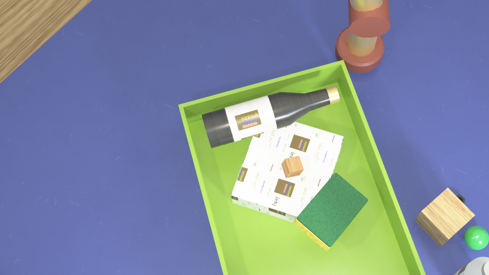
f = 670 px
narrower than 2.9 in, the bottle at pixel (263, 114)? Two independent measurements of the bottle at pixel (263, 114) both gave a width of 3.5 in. no
